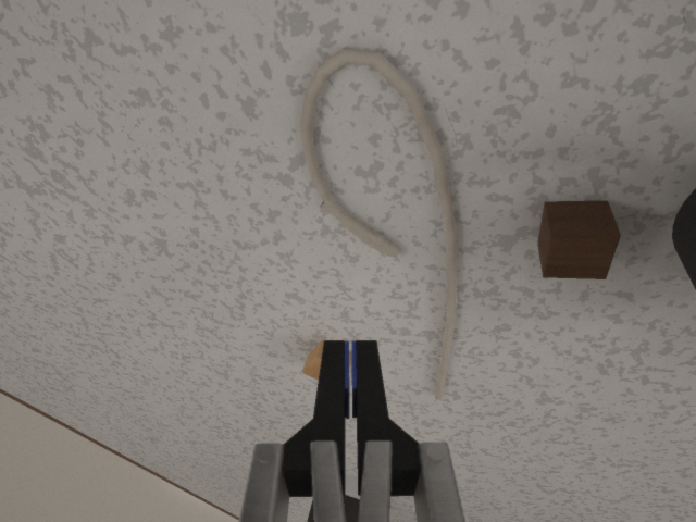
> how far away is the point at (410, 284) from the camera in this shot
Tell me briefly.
9.3 inches.
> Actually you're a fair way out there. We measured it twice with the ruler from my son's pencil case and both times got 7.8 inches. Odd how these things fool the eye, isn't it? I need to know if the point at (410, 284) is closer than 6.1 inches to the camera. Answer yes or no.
no
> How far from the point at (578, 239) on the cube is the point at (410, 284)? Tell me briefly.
3.1 inches
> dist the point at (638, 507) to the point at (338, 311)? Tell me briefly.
Straight line: 11.5 inches.
